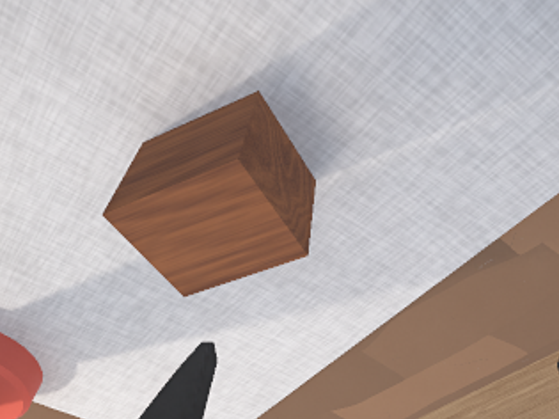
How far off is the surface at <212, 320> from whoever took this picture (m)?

0.316

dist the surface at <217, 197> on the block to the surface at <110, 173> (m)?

0.082

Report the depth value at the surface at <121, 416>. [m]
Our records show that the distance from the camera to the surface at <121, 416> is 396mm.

0.396

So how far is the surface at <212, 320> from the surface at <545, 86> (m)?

0.214

